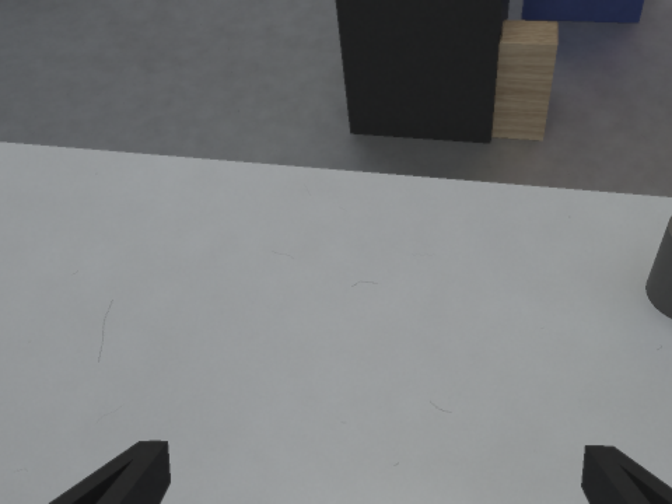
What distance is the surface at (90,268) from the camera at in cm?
24.9
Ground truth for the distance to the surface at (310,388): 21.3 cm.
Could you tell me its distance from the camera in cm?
21.3
